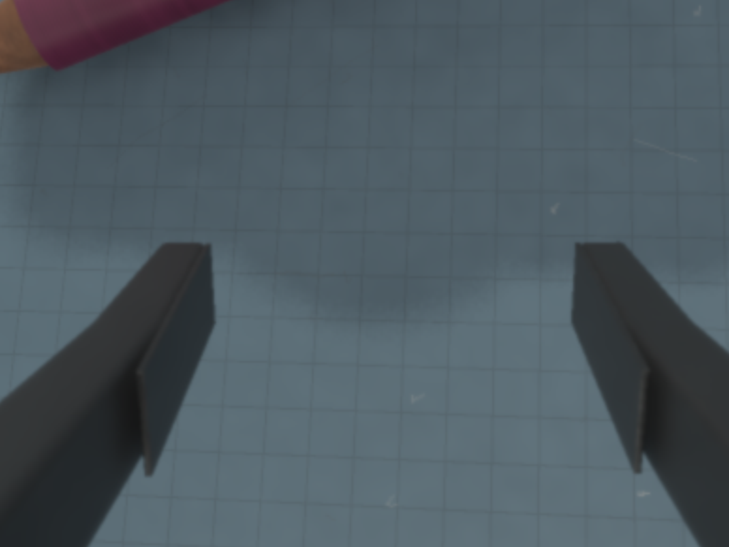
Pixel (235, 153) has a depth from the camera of 19.5 centimetres.
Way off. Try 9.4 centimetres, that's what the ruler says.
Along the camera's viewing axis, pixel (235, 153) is 9.4 centimetres out.
